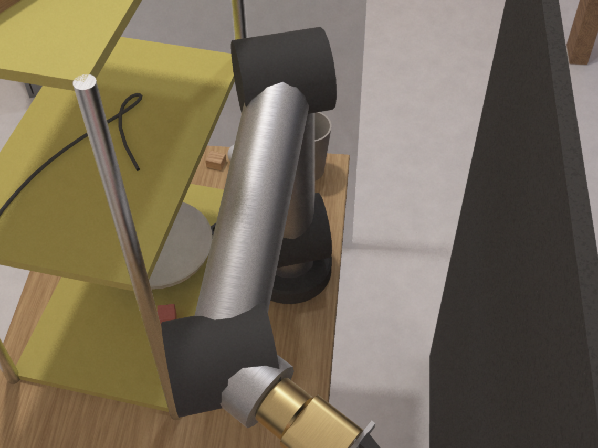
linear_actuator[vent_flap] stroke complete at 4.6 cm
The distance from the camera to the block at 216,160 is 152.3 cm.
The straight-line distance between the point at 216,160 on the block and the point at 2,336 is 96.9 cm.
